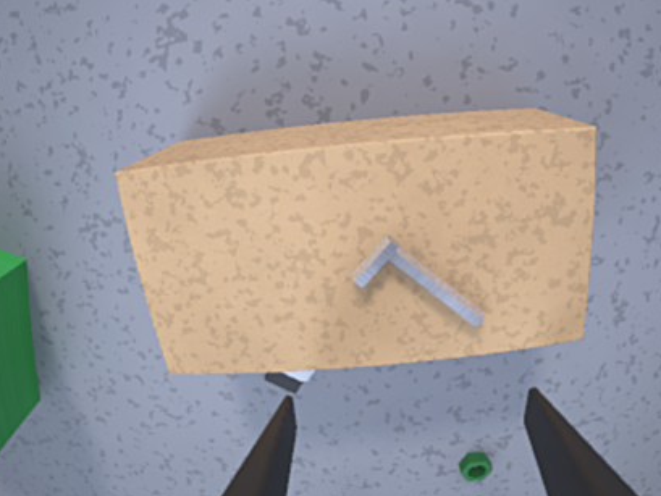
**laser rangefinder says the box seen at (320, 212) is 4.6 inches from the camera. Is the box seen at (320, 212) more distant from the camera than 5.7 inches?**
No.

